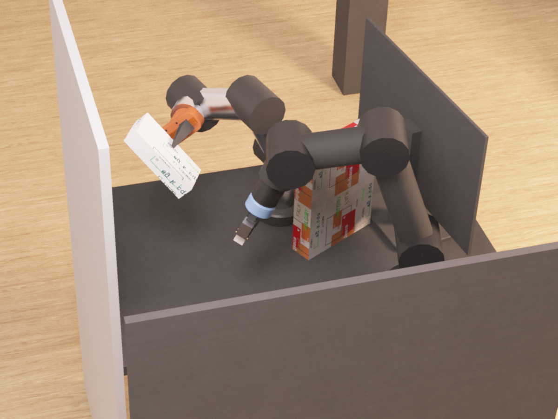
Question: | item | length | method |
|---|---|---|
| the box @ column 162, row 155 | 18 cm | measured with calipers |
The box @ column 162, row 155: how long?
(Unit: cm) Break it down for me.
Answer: True span = 18.0 cm (as stated)
Answer: 18.0 cm
